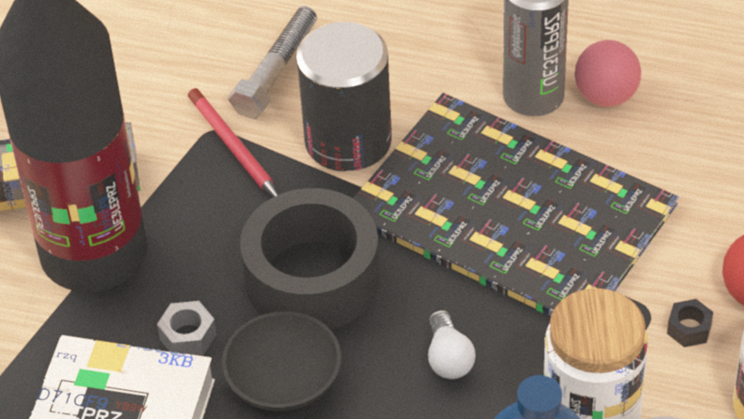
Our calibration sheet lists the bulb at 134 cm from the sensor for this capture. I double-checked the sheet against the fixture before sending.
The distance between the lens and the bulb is 134 cm.
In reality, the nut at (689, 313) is 3 cm wide.
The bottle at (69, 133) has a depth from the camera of 130 cm.
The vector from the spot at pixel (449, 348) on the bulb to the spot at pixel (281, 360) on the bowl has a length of 11 cm.
